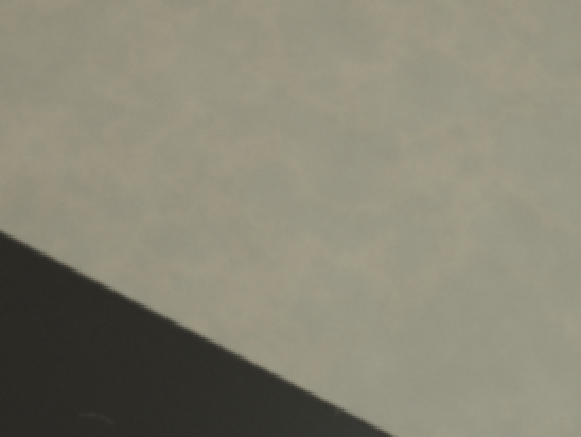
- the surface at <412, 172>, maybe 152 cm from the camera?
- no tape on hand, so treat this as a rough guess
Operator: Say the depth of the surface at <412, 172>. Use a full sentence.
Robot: The surface at <412, 172> sits 113 cm from the camera.
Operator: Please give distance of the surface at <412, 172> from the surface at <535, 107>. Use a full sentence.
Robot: The Euclidean distance from the surface at <412, 172> to the surface at <535, 107> measures 19 cm.
